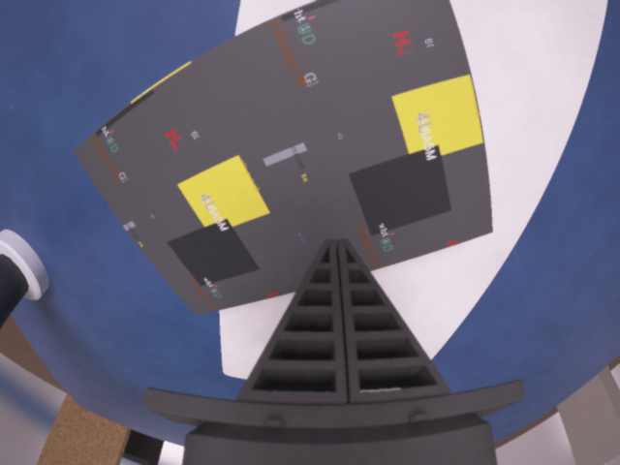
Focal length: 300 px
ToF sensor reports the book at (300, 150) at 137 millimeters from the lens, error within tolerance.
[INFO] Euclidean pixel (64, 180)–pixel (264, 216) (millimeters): 174
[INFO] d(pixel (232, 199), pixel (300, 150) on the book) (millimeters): 44
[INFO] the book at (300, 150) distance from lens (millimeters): 137
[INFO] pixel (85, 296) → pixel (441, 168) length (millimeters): 345
